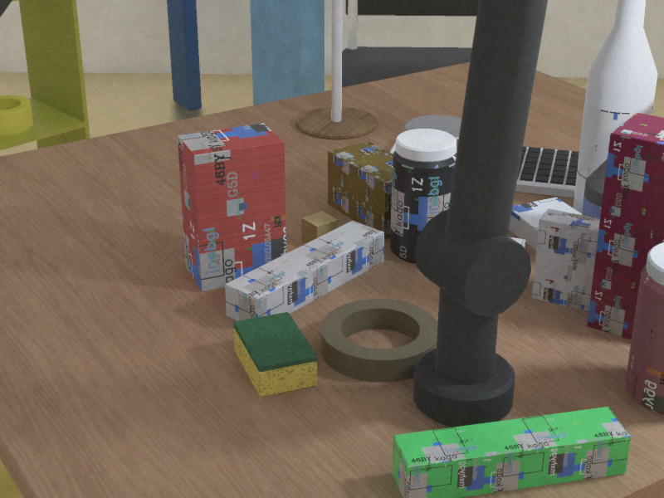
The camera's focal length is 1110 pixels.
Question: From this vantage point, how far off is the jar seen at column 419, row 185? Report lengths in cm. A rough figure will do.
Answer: Looks like 118 cm.

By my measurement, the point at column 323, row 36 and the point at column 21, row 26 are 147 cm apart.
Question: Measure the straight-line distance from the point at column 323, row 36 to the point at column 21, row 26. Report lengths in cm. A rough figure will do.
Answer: It comes to 147 cm.

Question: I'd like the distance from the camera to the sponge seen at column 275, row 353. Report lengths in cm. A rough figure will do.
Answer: That's 100 cm.

